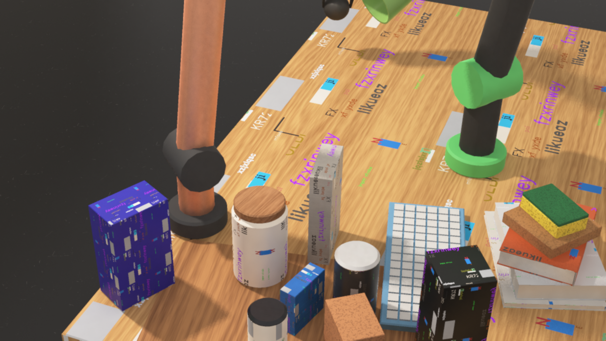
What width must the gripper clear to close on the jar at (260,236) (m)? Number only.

0.08

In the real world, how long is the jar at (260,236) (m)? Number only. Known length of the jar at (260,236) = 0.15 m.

0.15

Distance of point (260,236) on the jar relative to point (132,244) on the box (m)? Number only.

0.18

